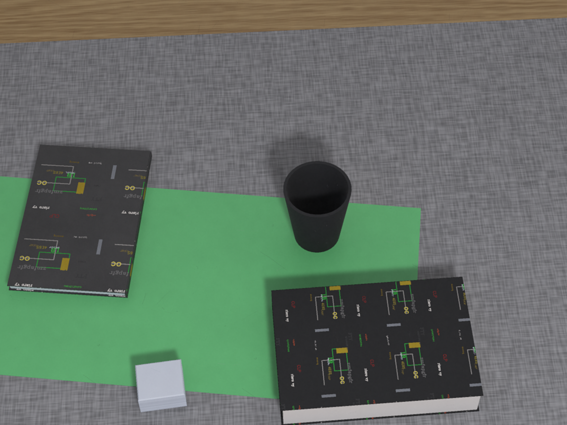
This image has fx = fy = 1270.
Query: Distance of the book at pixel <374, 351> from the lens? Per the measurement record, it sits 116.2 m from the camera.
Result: Roughly 116.2 cm. The 116.2 m figure must have the wrong number or unit.
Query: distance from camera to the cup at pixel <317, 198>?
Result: 126.3 cm
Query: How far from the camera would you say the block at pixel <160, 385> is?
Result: 115.5 cm
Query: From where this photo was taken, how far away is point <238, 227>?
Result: 127.9 cm
